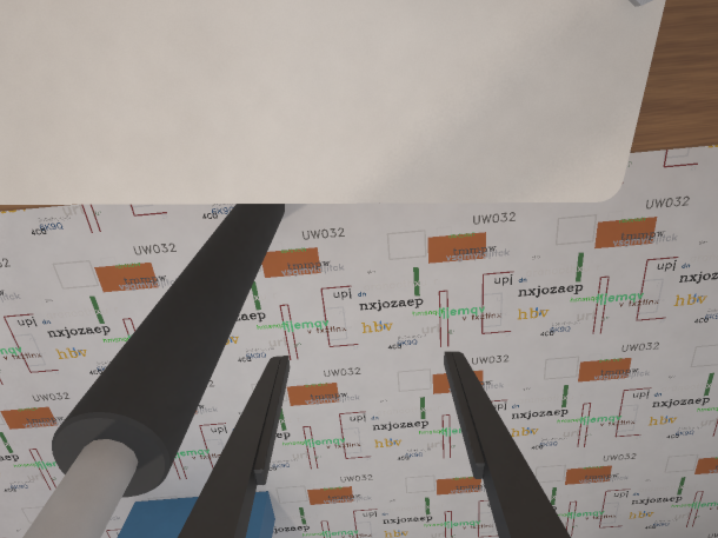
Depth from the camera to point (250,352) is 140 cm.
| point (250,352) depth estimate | 140 cm |
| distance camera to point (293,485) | 163.4 cm |
